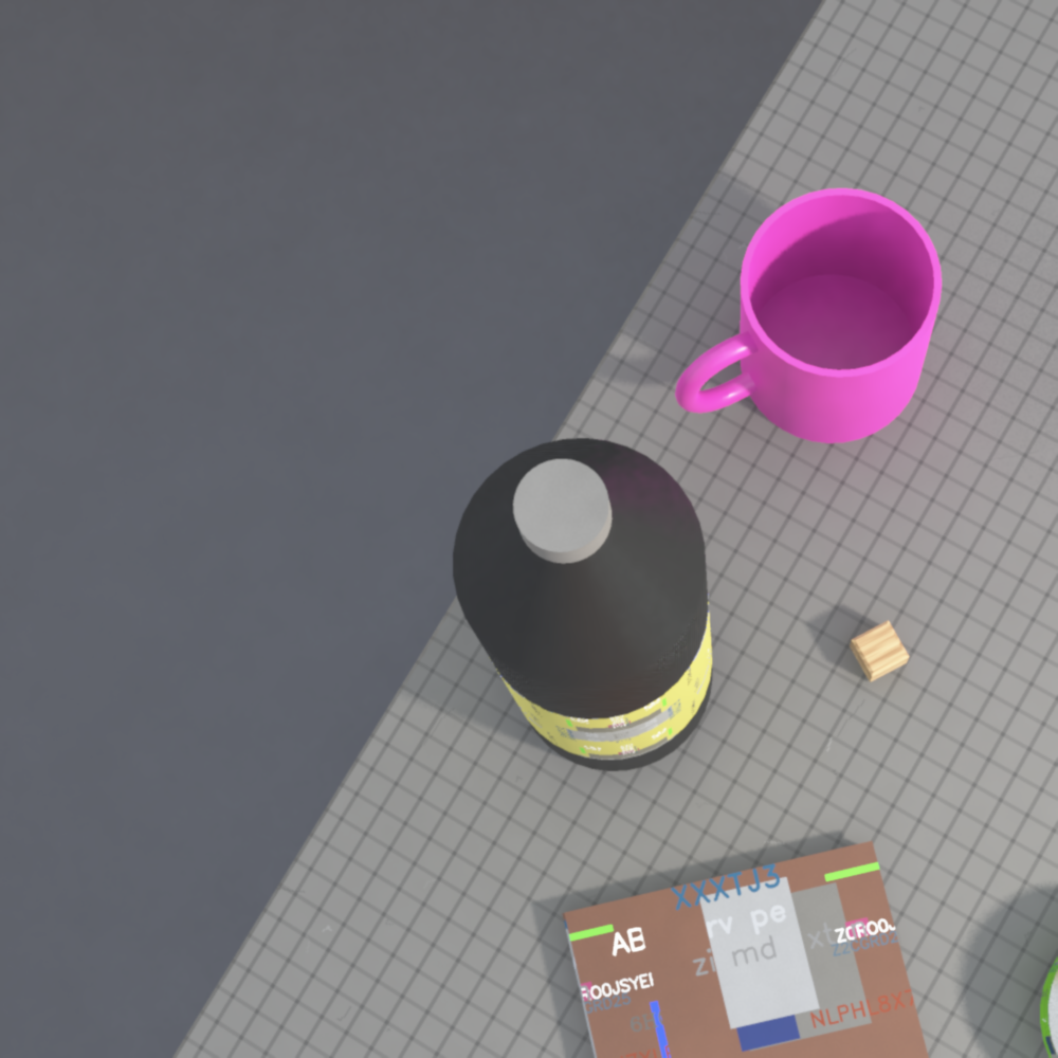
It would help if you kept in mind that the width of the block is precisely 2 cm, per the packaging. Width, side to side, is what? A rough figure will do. Using the given value, 2 cm.
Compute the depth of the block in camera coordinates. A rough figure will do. That's 100 cm.
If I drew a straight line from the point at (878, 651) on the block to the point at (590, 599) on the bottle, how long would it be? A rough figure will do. Straight line: 29 cm.
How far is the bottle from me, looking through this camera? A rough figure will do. 75 cm.
